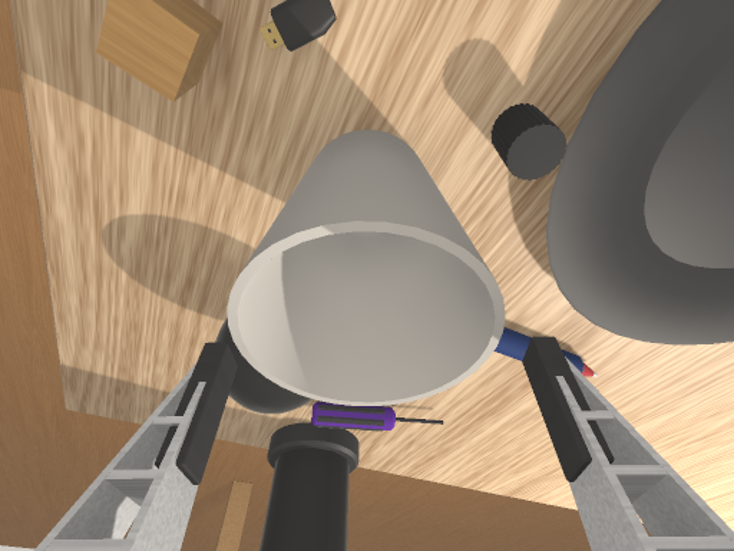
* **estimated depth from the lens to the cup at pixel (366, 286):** 18 cm
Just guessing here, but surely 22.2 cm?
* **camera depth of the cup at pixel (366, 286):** 18 cm
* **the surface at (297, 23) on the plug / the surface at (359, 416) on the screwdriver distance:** 27.5 cm
